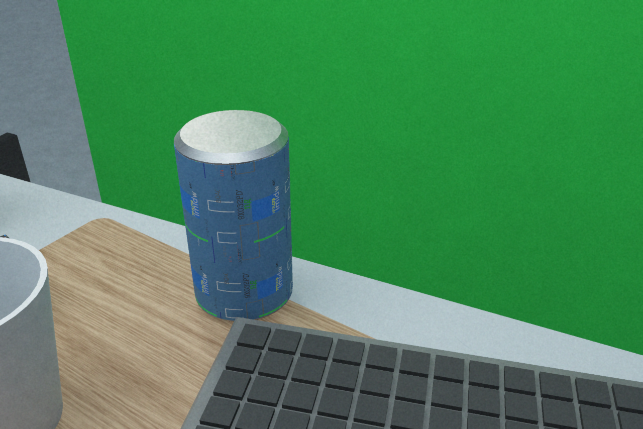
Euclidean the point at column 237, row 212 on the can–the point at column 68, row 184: 219 cm.
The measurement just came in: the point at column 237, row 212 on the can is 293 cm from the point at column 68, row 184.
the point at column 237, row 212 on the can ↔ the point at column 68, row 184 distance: 293 cm.
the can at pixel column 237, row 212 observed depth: 47 cm.
